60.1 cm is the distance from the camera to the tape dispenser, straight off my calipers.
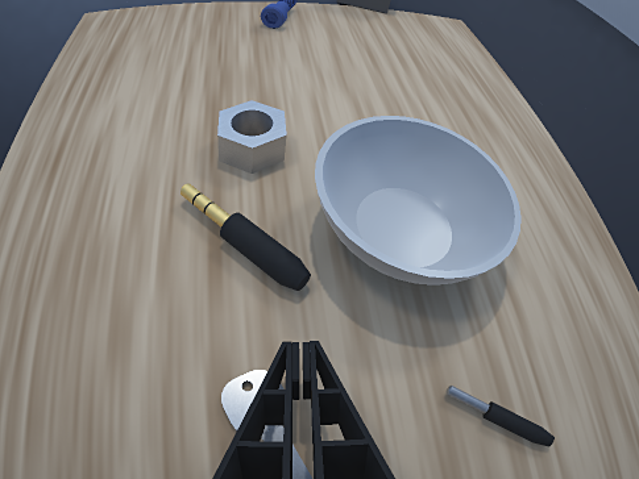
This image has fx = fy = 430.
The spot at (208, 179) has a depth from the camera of 19.8 cm.
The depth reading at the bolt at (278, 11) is 28.3 cm.
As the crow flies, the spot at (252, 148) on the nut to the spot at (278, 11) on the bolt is 15.5 cm.
